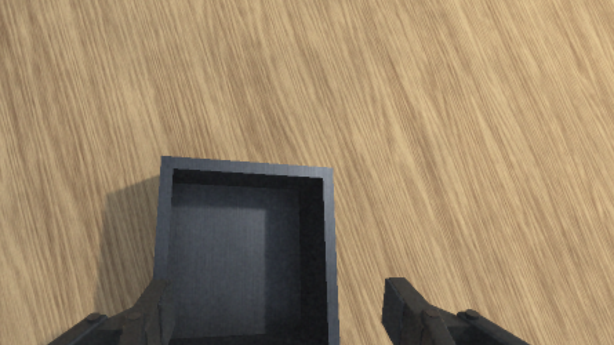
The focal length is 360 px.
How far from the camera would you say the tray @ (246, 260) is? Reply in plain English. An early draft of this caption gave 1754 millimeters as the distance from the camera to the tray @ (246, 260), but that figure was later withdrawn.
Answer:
The distance from the camera to the tray @ (246, 260) is 235 millimeters.
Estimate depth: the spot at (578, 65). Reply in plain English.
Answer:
The range from the camera to the spot at (578, 65) is 415 millimeters.
